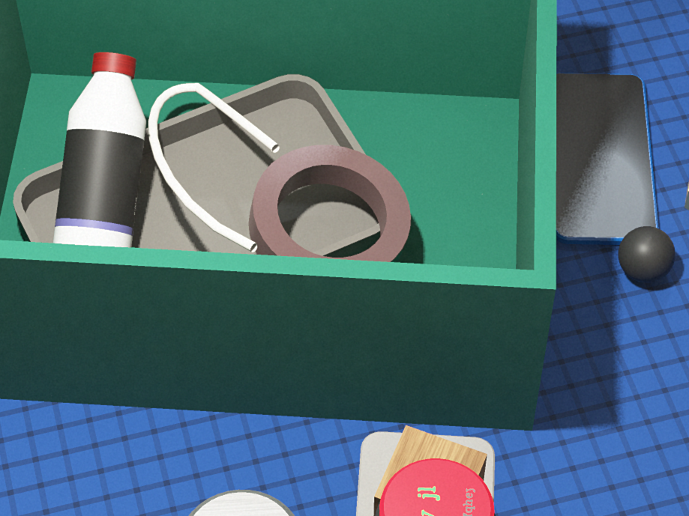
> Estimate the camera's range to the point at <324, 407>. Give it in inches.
48.9
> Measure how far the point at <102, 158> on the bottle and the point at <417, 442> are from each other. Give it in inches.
13.2
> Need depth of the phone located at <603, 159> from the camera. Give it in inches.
54
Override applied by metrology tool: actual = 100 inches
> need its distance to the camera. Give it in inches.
100
